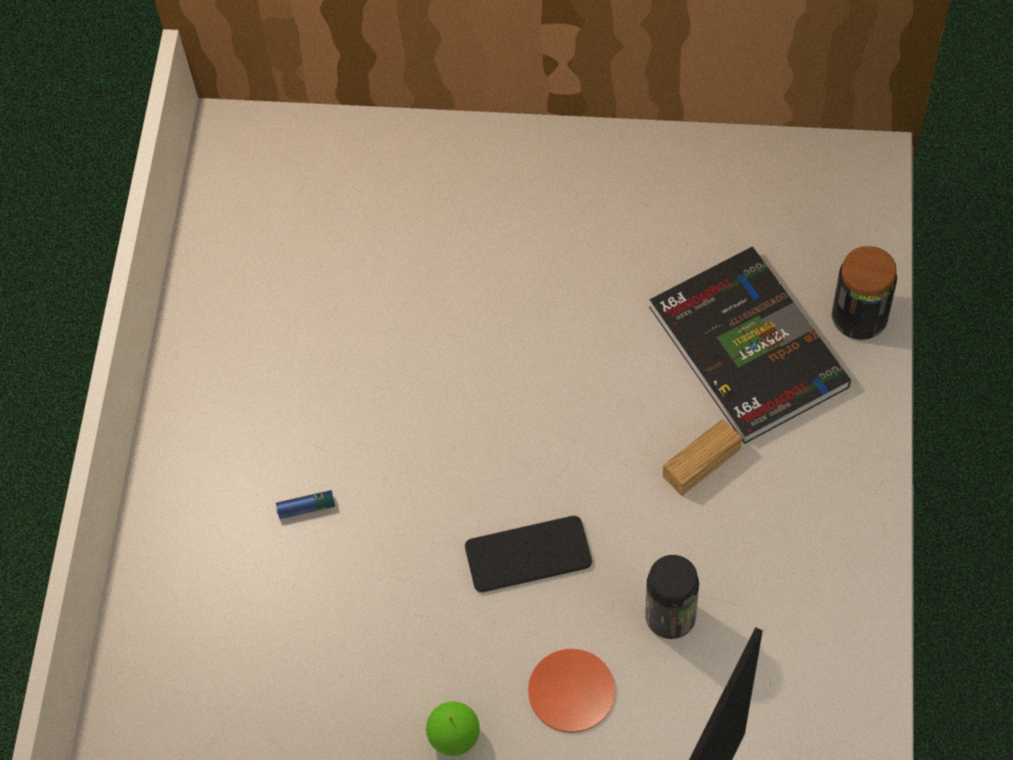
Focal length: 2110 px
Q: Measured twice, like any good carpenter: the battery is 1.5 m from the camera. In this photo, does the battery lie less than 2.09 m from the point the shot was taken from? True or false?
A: true
